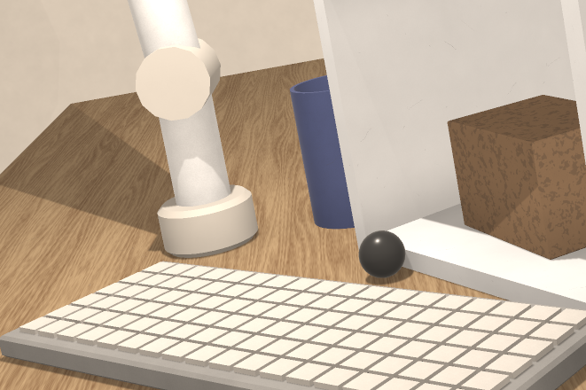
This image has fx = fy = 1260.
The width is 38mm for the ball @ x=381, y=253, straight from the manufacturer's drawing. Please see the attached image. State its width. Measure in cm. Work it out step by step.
Physical size ≈ 3.8 cm (your figure)
Answer: 3.8 cm
